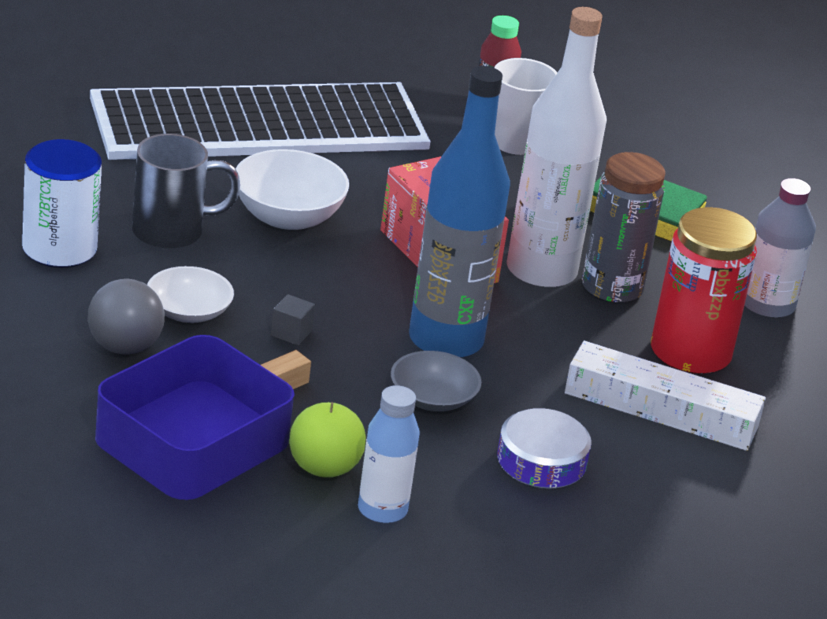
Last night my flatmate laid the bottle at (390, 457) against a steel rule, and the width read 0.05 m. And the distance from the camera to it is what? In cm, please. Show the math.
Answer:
Physical size = 5.0 cm (from the question)
Edges: (366, 450), (415, 457)
Size in pixels = √((415 − 366)² + (457 − 450)²) = 49 px
Focal length ≈ 2450 px
Depth = focal length × physical size ÷ size in pixels = 2450 × 5.0 ÷ 49 = 250.0 cm
